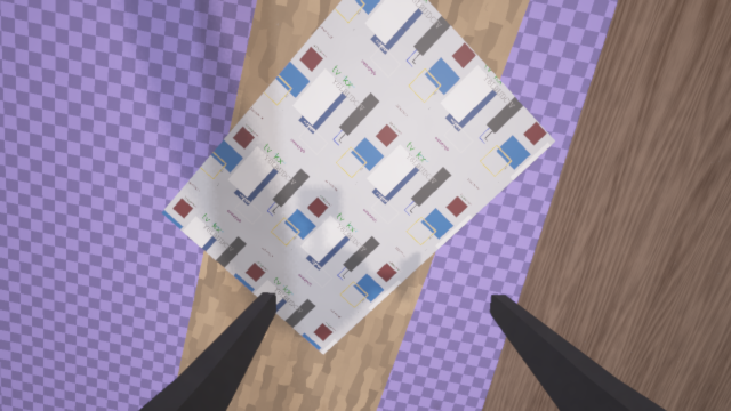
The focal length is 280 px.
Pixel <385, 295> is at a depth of 270 millimeters.
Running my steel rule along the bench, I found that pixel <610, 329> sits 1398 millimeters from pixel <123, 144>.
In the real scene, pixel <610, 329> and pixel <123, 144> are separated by 1398 millimeters, point to point.
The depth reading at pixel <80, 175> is 260 millimeters.
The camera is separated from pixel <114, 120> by 250 millimeters.
